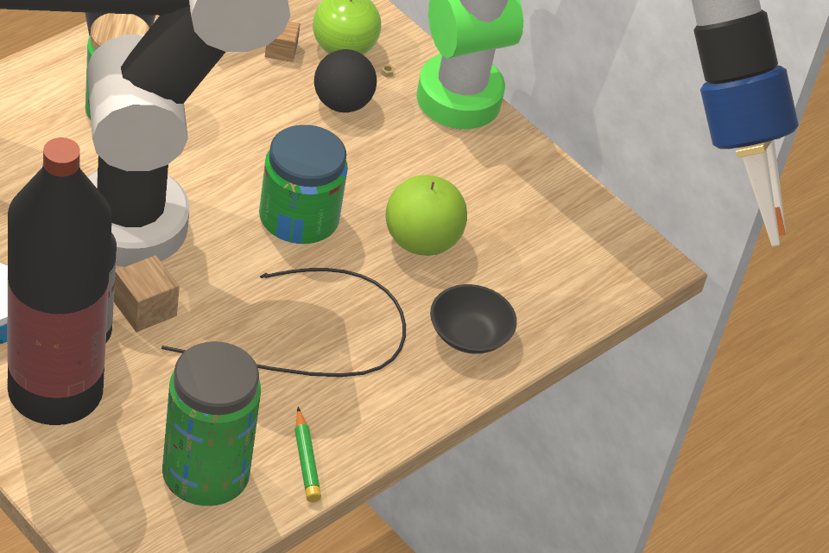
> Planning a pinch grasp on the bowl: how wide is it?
about 0.08 m
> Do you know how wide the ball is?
about 0.07 m
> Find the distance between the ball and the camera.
about 2.3 m
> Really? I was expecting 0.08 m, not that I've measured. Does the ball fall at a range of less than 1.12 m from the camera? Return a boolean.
false
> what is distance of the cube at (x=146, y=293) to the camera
about 2.08 m
